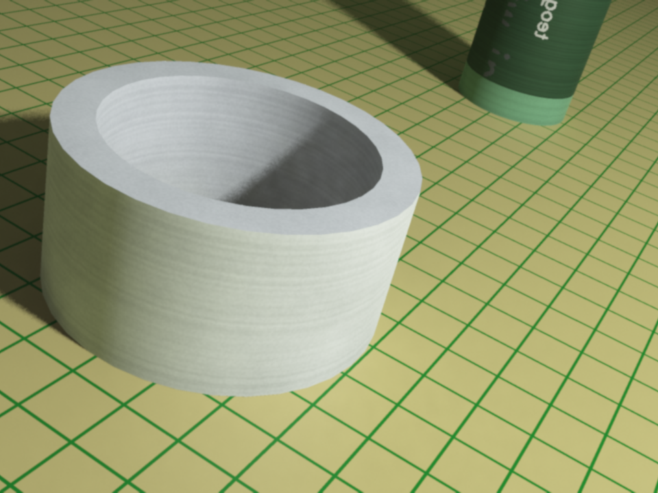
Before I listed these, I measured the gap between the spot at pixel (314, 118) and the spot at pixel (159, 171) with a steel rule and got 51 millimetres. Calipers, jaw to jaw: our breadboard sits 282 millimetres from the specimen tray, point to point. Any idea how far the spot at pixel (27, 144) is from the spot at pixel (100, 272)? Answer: 114 millimetres
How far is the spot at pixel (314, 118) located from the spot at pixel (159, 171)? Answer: The answer is 51 millimetres.
